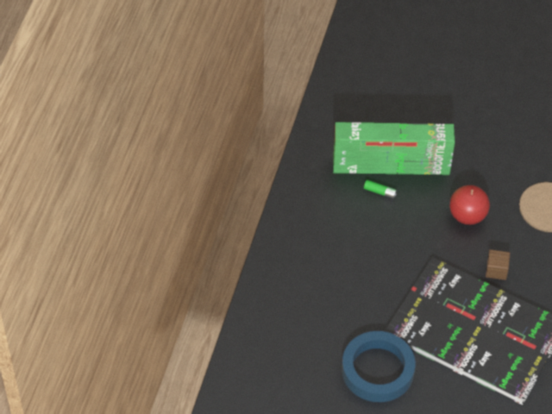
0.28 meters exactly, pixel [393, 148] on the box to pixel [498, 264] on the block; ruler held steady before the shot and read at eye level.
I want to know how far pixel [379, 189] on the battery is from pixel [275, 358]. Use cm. Around 39 centimetres
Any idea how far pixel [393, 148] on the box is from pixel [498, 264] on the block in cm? 28 centimetres
